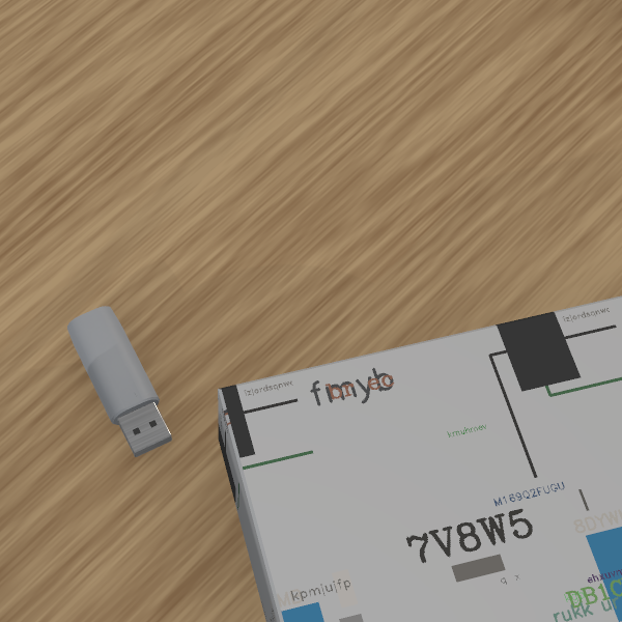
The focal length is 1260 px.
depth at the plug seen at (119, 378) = 37 centimetres
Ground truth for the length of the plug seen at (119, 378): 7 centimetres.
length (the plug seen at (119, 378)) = 7 centimetres
